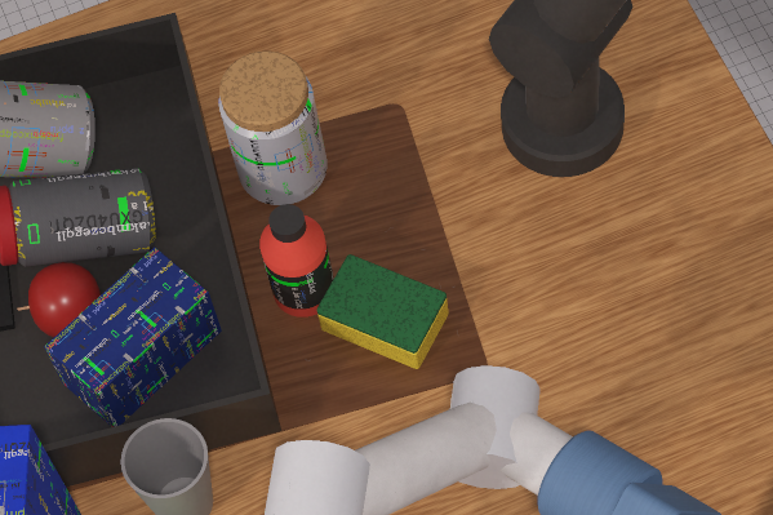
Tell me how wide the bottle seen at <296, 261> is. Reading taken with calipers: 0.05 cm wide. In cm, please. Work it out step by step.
0.05 cm can't be right, so I'll go by the picture.
Distance ≈ 179.4 cm
Edge pixels: (266, 267), (326, 252)
Size in the image = √((326 - 266)² + (267 - 252)²) = 62 px
Focal length ≈ 2110 px
Actual size = distance · size in the image / focal length = 179.4 · 62 / 2110 = 5.3 cm
